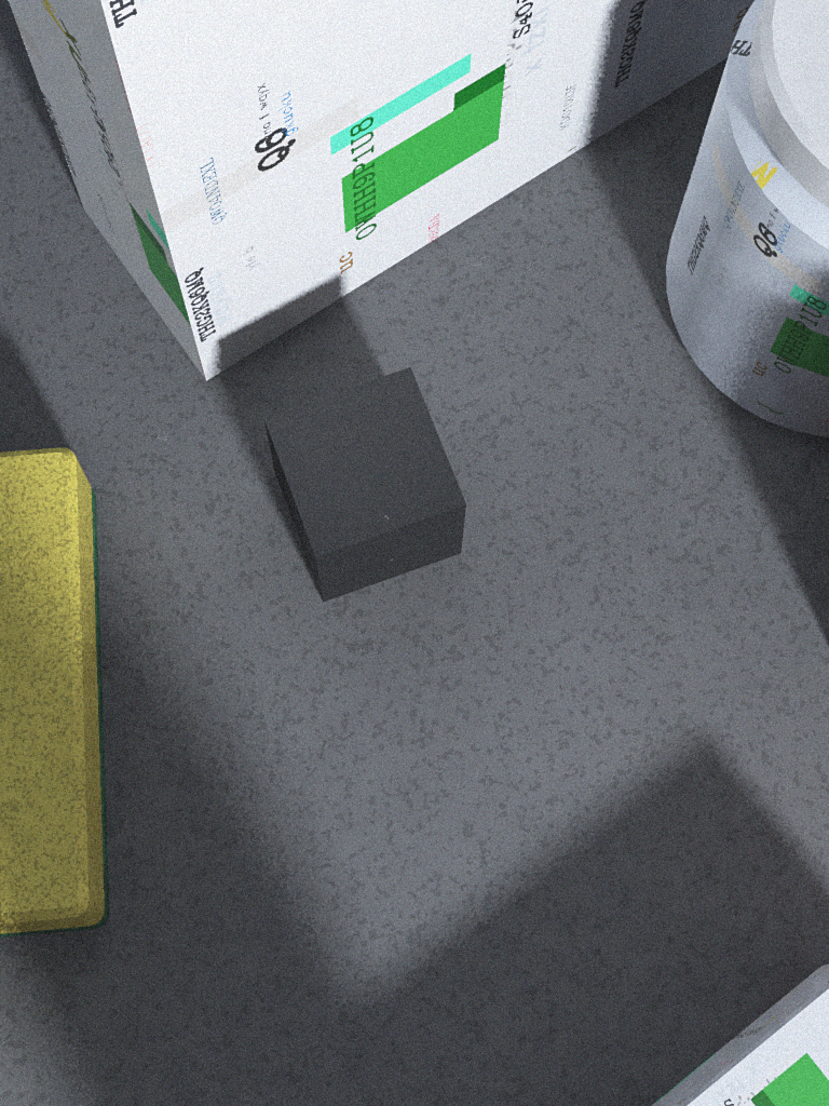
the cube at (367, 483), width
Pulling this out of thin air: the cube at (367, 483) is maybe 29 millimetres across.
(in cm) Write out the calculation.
Depth ≈ 38.2 cm
Opposite edges: (289, 510), (446, 455)
Size in pixels = √((446 - 289)² + (510 - 455)²) = 166 px
Focal length ≈ 1660 px
Real size = depth × size in pixels / focal length = 38.2 × 166 / 1660 = 3.8 cm
